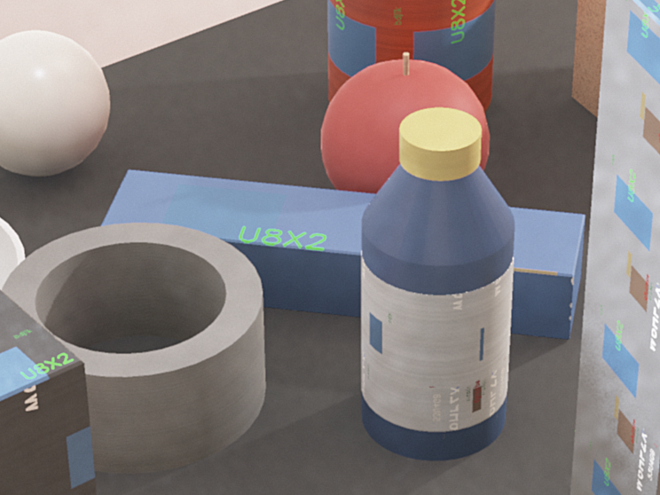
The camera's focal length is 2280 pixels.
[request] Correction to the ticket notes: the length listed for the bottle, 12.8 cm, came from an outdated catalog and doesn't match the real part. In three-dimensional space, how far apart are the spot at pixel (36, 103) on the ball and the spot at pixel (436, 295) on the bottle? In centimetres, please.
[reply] 25.8
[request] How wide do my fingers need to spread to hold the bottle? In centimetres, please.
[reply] 5.7
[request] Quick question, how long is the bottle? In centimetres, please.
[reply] 14.2
